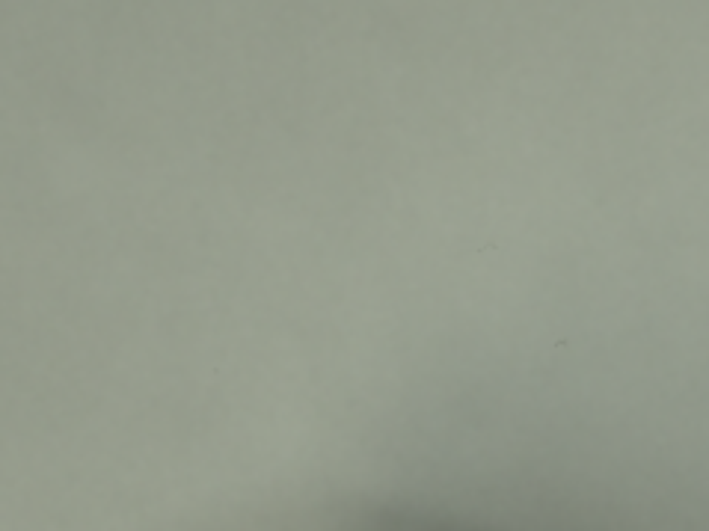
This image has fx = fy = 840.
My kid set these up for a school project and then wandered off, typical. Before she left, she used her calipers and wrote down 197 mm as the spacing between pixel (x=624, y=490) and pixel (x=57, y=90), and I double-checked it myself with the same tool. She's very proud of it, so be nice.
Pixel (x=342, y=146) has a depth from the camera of 233 mm.
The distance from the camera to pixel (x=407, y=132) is 229 mm.
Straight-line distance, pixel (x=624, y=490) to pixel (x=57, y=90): 197 mm.
